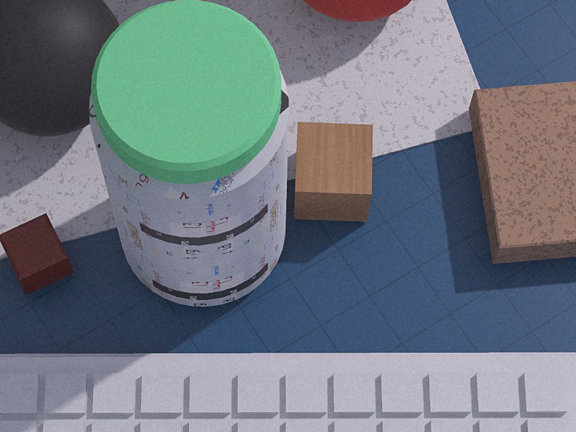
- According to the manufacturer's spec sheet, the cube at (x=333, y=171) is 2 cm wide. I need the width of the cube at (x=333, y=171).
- 2 cm.
